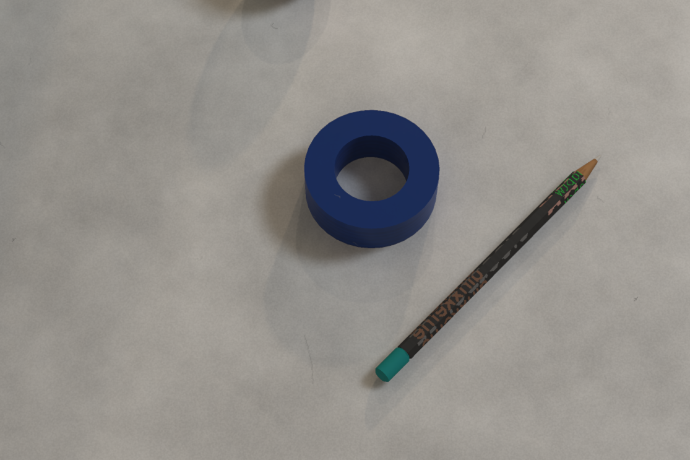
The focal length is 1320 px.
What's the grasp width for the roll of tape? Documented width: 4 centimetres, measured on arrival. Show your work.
Physical size = 4.0 cm, as given
So the width is 4.0 cm.
